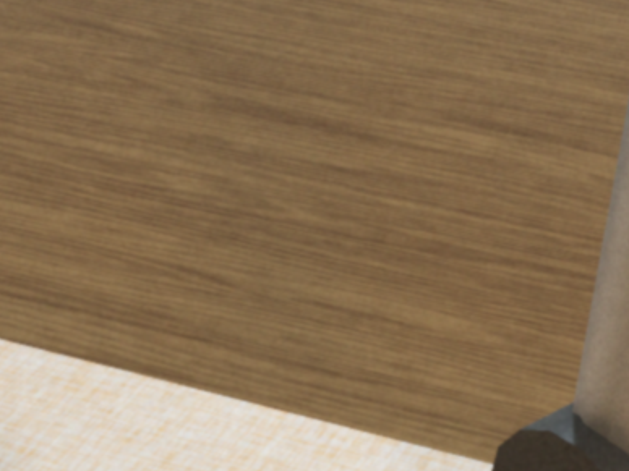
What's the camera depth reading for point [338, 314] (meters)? About 3.02 metres.
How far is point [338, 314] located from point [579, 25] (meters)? About 0.97 metres.
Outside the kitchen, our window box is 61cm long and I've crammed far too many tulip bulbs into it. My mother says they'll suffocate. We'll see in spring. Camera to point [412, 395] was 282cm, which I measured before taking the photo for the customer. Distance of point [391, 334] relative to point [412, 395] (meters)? About 0.14 metres.
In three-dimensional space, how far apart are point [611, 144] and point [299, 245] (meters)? About 0.53 metres.
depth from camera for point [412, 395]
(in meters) 2.82 metres.
